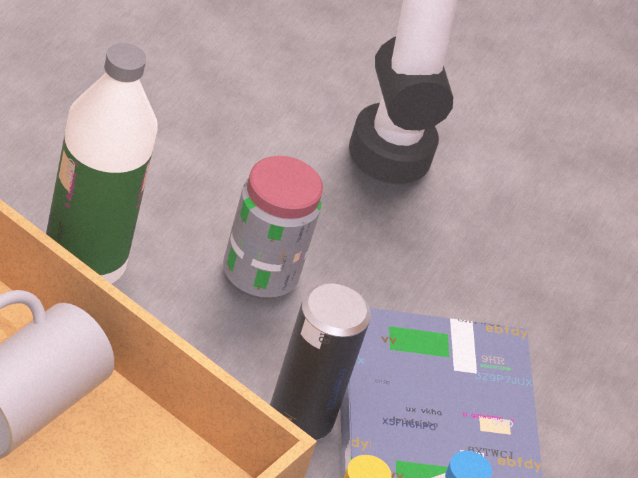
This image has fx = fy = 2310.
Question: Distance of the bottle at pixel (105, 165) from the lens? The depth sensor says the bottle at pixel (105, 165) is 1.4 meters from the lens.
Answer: 1.4 meters

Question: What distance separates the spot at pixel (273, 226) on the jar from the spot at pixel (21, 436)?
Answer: 0.2 meters

